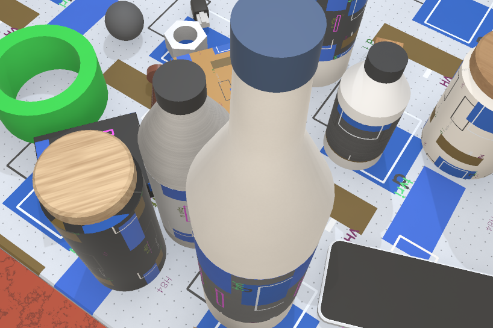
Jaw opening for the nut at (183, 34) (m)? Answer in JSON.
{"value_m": 0.041}
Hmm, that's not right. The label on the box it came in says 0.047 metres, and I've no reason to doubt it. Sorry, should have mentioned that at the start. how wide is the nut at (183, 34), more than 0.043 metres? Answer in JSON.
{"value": true}
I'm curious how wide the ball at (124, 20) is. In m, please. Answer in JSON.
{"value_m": 0.044}
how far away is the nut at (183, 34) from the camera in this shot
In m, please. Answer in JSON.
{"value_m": 0.621}
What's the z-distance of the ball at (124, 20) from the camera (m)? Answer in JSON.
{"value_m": 0.59}
